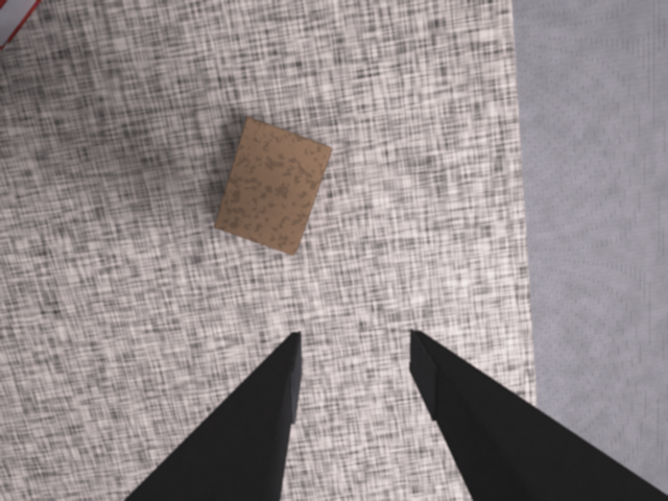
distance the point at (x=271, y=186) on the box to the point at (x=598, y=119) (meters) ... 1.242
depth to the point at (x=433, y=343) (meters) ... 0.116
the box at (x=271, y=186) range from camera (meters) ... 0.212
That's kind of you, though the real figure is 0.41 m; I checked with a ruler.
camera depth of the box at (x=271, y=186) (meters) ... 0.41
